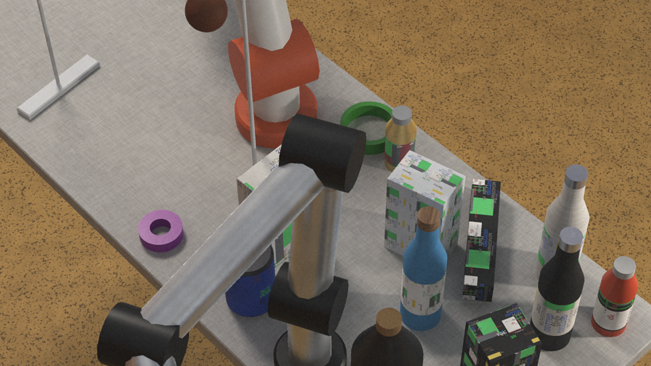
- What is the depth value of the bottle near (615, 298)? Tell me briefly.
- Roughly 1.82 m from the viewpoint.
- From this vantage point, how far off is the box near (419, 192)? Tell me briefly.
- Approximately 1.86 m.
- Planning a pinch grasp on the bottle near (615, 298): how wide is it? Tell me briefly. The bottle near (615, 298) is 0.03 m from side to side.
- It's 0.03 m, as stated.
